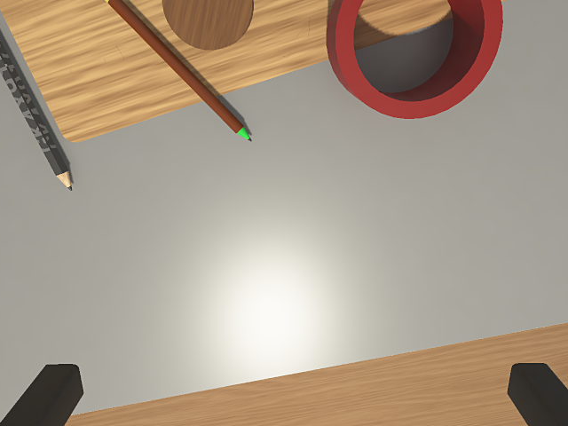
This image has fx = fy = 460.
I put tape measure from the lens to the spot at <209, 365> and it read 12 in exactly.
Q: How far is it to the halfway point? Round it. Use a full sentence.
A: That comes to 6 in.
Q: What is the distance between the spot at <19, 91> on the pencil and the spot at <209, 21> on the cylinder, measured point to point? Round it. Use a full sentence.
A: From the spot at <19, 91> on the pencil to the spot at <209, 21> on the cylinder it is 4 in.
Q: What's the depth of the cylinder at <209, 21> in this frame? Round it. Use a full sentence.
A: Relative to the camera, the cylinder at <209, 21> sits at a depth of 8 in.
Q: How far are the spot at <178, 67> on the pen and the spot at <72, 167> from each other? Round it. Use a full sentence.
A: The vector from the spot at <178, 67> on the pen to the spot at <72, 167> has a length of 3 in.
